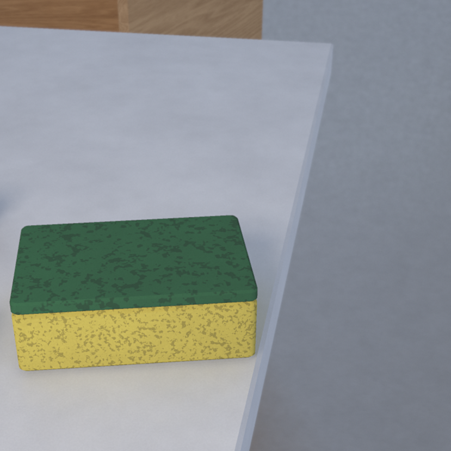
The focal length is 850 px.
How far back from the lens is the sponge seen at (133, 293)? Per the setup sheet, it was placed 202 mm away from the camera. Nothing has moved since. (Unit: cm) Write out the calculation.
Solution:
Depth = 20.2 cm (given)
No estimate is needed, so the answer is 20.2 cm.
